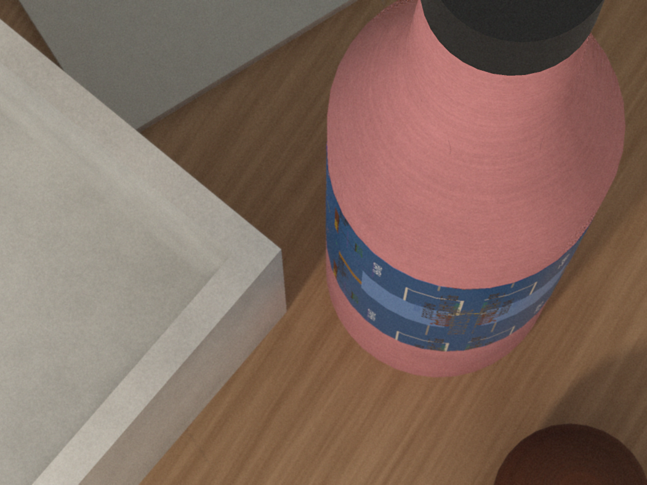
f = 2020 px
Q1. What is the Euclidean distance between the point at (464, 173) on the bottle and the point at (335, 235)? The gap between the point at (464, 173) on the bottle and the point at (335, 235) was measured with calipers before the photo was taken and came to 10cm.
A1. 10cm

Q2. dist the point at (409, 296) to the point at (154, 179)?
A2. about 7.8cm

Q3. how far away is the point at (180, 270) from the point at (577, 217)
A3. about 18.7cm

